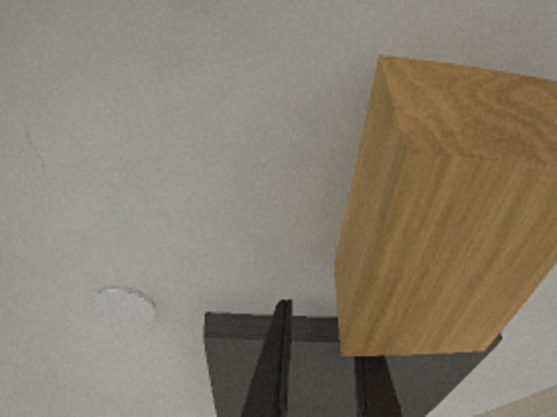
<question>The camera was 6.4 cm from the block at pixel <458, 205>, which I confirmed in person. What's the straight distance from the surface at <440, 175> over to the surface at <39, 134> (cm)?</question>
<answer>7.5 cm</answer>
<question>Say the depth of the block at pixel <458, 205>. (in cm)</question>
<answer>6.4 cm</answer>
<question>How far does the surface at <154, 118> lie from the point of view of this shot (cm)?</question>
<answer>8.4 cm</answer>
